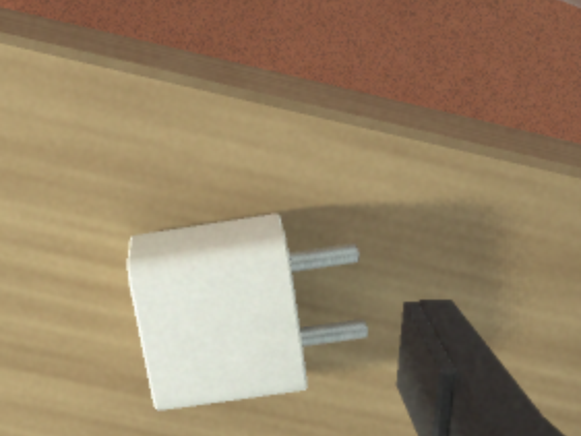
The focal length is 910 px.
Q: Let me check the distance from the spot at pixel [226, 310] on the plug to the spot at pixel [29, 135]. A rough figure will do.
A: Roughly 6 cm.
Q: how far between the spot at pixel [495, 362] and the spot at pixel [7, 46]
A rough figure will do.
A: Roughly 13 cm.
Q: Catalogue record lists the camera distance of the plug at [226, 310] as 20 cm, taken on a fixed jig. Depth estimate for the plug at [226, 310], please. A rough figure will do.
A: 20 cm.
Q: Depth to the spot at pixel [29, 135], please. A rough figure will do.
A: Roughly 20 cm.
